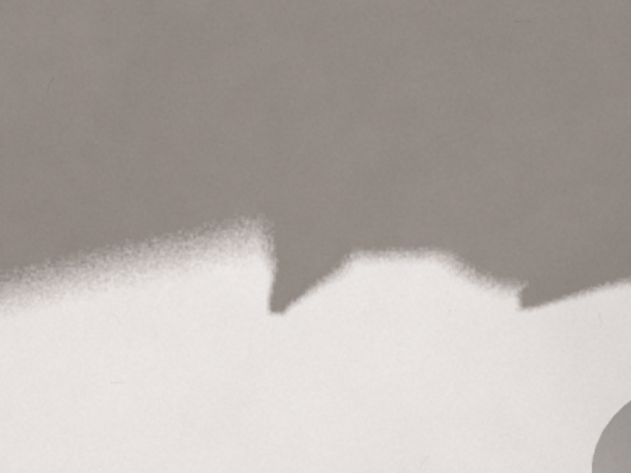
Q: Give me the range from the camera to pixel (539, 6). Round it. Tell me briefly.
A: Depth: 0.19 metres.
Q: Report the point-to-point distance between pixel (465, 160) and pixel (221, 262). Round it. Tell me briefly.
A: About 0.09 metres.
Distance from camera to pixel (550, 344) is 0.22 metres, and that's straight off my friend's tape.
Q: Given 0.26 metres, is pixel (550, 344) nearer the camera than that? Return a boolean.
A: True
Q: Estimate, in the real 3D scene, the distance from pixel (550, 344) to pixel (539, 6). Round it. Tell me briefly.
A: 0.11 metres
